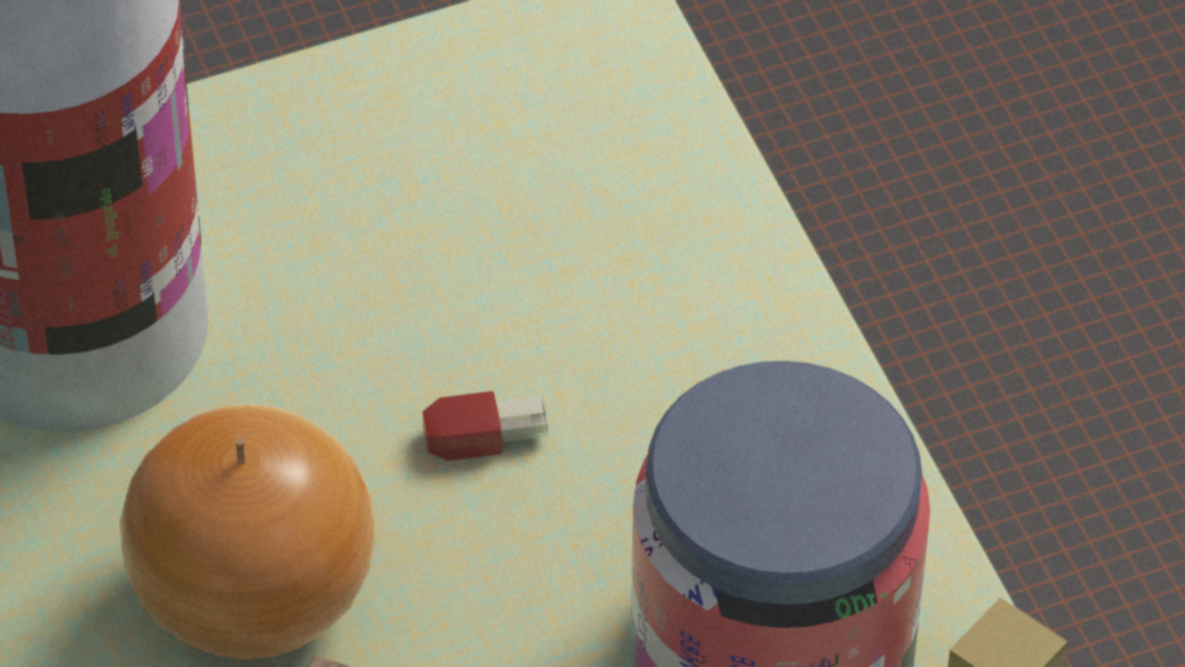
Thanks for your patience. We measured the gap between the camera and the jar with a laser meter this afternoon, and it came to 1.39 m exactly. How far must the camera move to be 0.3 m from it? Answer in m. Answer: 1.09 m
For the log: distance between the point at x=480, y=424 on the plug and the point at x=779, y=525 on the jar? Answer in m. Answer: ~0.16 m
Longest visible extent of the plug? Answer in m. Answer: ~0.04 m
